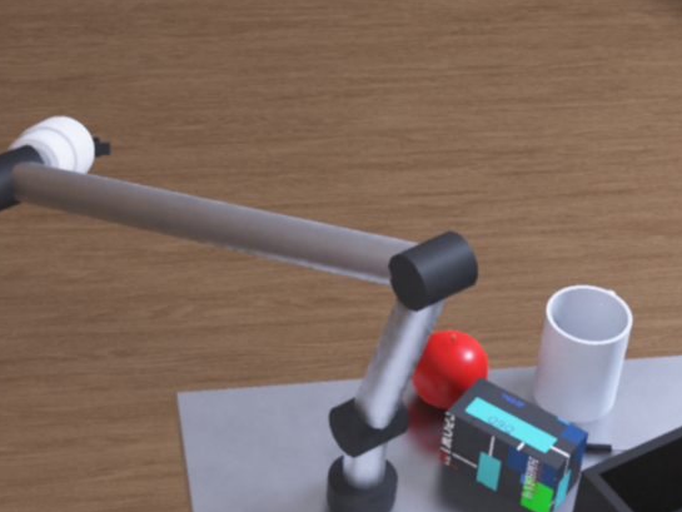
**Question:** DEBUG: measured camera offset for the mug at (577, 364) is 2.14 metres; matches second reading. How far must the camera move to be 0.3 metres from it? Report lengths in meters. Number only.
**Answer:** 1.84

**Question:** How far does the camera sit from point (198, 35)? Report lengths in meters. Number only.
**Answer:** 4.05

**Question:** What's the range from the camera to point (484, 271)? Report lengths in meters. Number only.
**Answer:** 3.52

